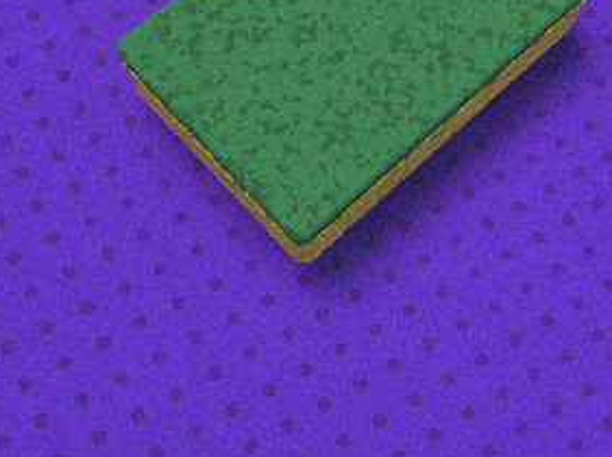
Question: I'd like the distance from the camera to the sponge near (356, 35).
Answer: roughly 9.5 in

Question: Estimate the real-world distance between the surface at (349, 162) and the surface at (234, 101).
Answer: roughly 1.3 in

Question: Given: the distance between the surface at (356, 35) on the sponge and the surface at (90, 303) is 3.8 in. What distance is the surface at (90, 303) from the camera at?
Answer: roughly 10.1 in

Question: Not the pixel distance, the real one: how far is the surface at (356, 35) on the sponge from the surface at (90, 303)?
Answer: 3.8 in

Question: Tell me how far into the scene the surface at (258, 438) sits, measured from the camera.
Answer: roughly 9.7 in

